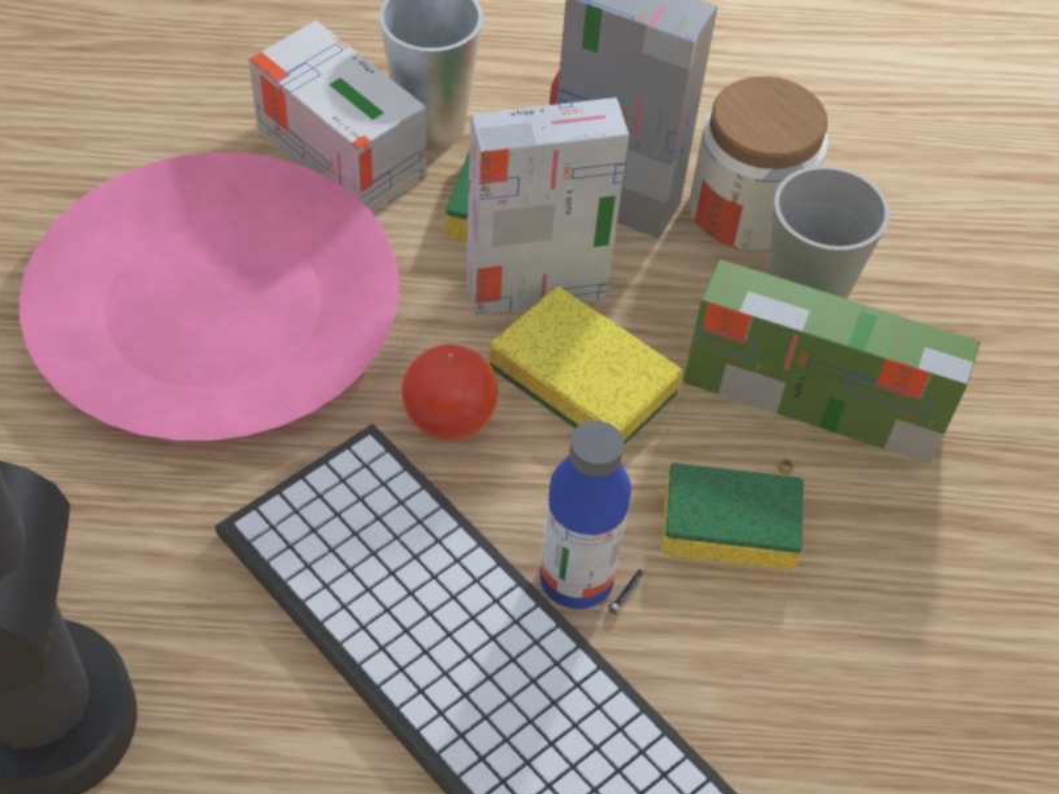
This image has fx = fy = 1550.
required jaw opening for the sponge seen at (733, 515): 0.06 meters
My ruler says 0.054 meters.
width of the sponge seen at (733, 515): 0.054 meters
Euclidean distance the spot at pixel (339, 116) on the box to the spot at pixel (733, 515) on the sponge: 0.368 meters
